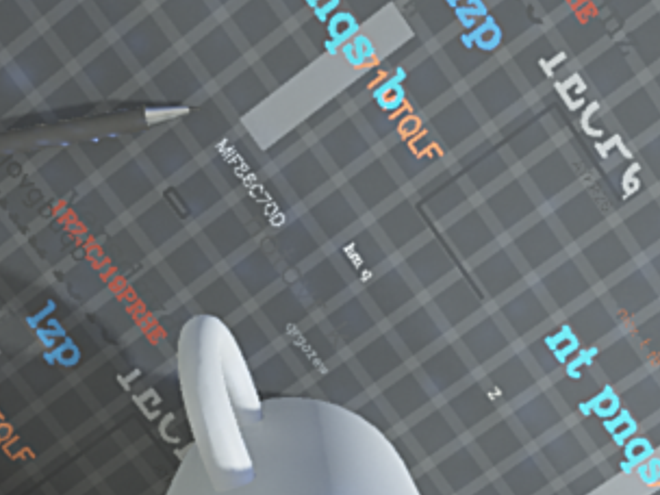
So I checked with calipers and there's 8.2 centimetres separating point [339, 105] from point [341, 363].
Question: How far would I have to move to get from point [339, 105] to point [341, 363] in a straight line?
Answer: 8.2 centimetres

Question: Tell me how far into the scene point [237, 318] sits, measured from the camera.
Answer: Approximately 24.5 centimetres

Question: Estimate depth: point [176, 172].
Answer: Approximately 24.3 centimetres

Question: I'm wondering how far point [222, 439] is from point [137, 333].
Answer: Approximately 9.5 centimetres

